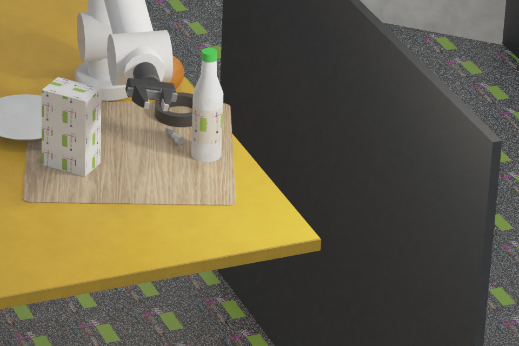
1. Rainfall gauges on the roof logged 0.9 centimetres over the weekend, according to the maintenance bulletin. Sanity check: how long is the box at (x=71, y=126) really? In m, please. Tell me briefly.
It's 0.18 metres long.
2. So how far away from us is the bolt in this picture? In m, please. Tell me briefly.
Looks like 5.45 metres.
